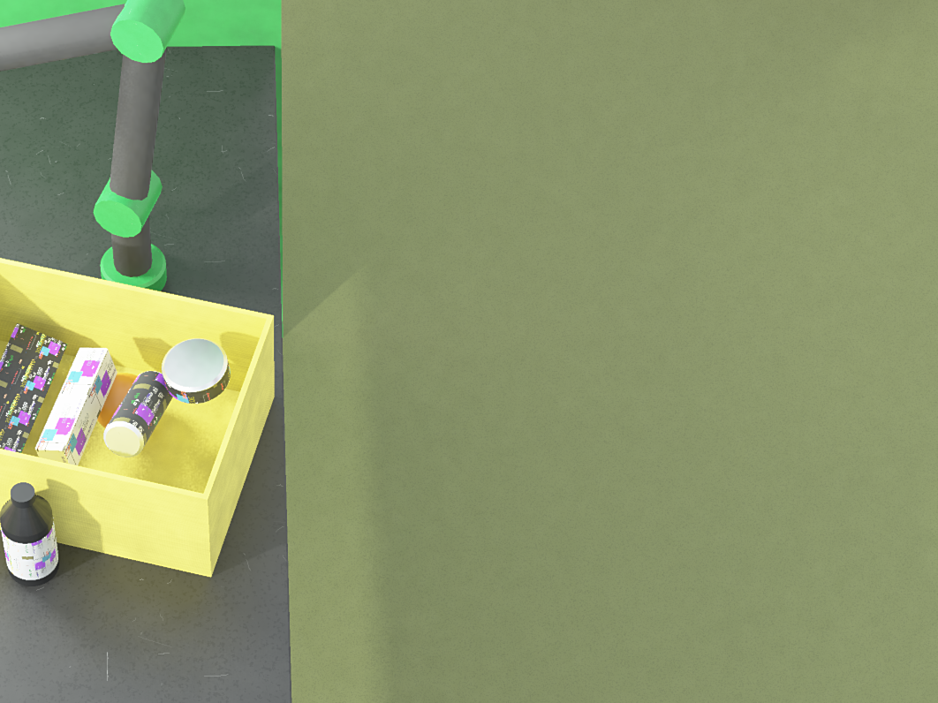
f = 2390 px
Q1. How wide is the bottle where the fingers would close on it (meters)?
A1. 0.06

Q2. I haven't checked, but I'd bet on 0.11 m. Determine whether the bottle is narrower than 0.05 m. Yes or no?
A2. no

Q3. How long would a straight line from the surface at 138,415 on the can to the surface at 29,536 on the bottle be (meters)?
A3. 0.21

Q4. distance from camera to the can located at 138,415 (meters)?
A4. 3

